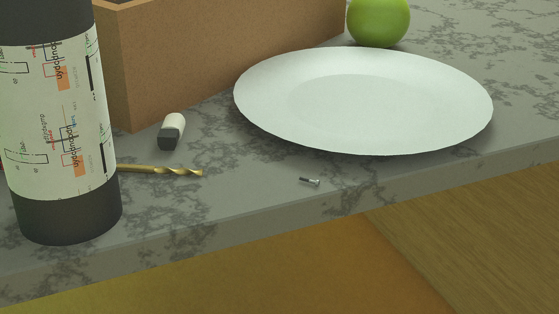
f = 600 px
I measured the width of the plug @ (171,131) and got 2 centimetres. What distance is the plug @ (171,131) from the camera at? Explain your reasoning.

Actual size = 2.0 cm, as given
Edge pixels: (161, 127), (181, 136)
Size in the image = √((181 − 161)² + (136 − 127)²) = 22 px
Distance = focal length × actual size ÷ size in the image = 600 × 2.0 ÷ 22 = 54.5 cm
